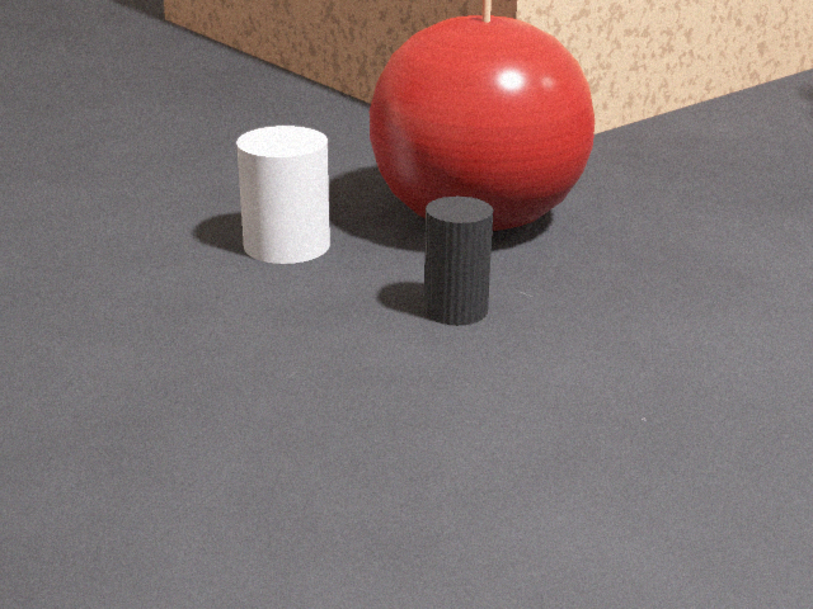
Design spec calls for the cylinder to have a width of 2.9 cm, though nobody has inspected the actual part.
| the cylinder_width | 2.6 cm |
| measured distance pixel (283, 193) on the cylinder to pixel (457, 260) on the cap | 6.1 cm |
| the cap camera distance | 28.9 cm |
